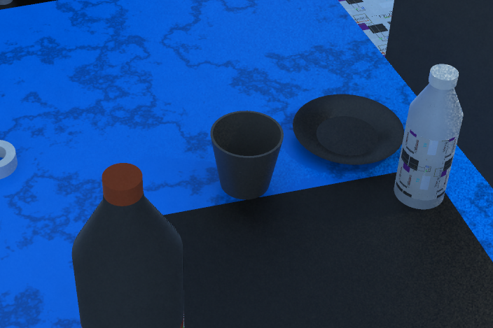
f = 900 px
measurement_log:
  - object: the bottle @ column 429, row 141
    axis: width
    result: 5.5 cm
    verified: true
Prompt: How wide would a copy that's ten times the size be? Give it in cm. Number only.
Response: 55

